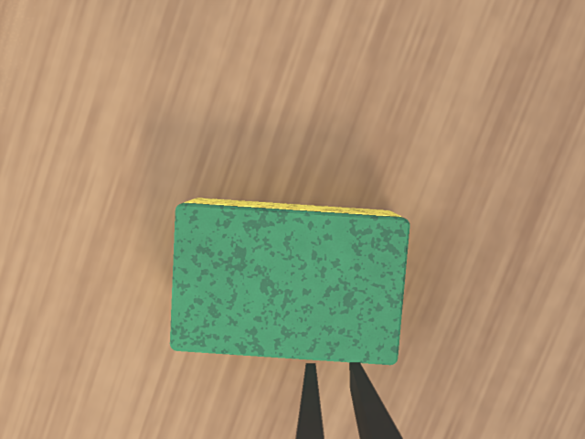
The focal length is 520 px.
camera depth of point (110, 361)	25 cm.
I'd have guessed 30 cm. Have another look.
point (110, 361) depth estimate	25 cm.
